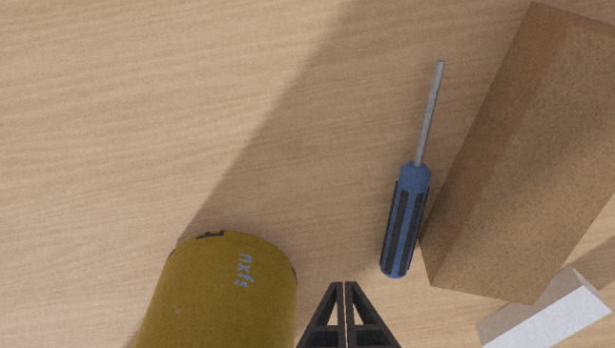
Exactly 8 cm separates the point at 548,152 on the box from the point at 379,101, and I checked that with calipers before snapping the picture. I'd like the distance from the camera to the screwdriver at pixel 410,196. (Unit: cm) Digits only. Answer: 24.8
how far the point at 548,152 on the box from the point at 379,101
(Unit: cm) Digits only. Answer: 8
